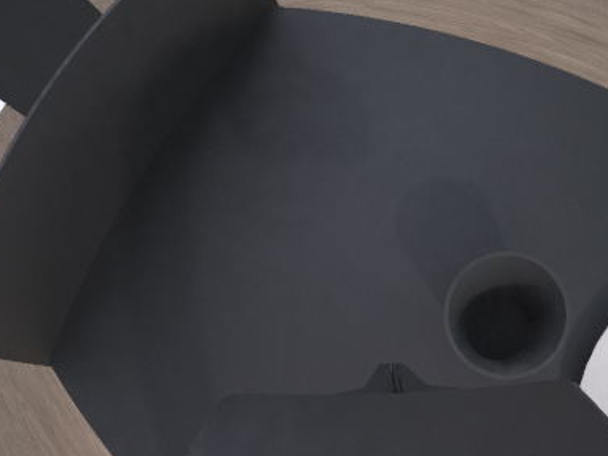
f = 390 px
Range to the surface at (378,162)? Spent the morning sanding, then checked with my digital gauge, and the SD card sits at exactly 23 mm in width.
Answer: 398 mm
